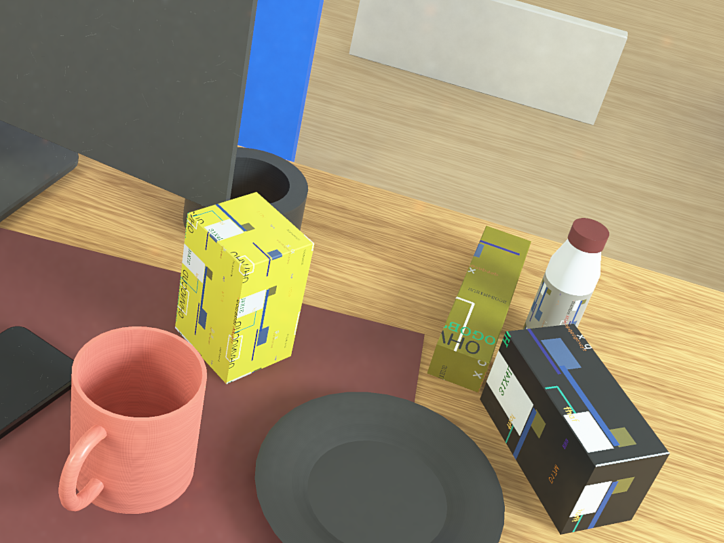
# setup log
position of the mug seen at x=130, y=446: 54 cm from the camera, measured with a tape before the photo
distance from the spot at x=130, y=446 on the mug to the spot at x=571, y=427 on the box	26.2 cm
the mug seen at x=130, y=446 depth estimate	54 cm
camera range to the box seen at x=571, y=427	61 cm
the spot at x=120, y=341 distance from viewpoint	58.3 cm
